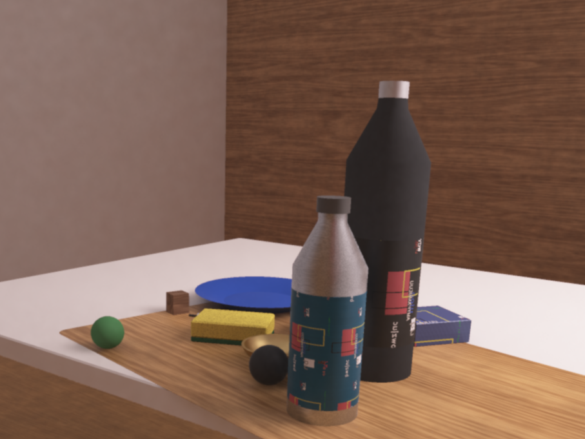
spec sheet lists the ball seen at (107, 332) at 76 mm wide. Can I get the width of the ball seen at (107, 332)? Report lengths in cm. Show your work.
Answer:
Real size ≈ 7.6 cm (as stated)
Answer: 7.6 cm
